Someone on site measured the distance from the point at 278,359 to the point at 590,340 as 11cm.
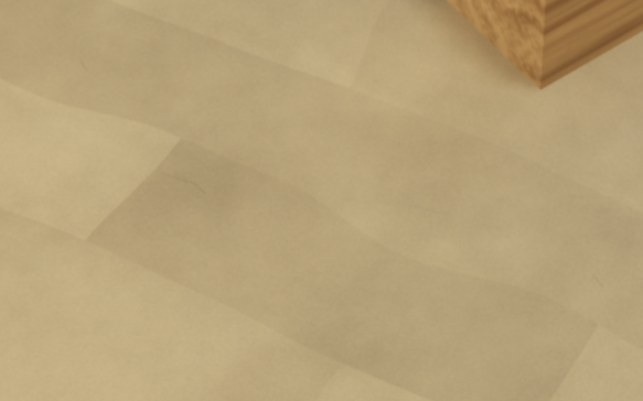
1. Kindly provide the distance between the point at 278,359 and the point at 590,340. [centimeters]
11cm
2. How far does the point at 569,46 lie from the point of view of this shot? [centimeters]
Approx. 90.1cm
